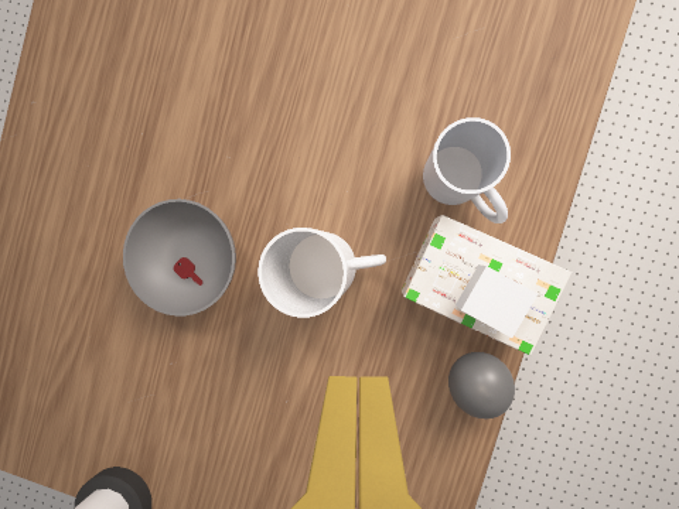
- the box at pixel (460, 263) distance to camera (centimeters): 33
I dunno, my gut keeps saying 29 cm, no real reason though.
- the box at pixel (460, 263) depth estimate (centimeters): 33
